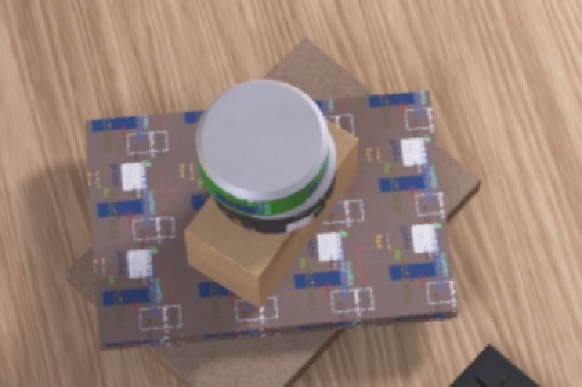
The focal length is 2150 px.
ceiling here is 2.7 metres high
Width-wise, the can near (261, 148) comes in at 0.08 metres.
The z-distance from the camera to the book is 1.47 metres.
